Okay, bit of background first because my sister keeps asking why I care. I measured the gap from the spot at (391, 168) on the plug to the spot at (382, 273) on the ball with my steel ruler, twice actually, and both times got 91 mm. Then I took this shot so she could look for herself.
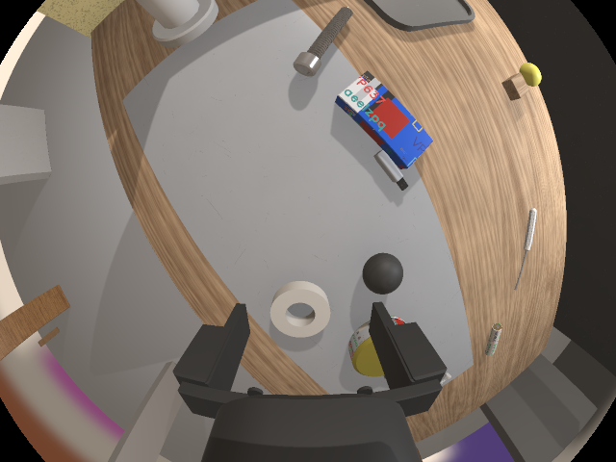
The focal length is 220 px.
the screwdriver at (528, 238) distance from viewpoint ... 201 mm.
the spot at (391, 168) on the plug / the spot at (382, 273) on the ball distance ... 91 mm.
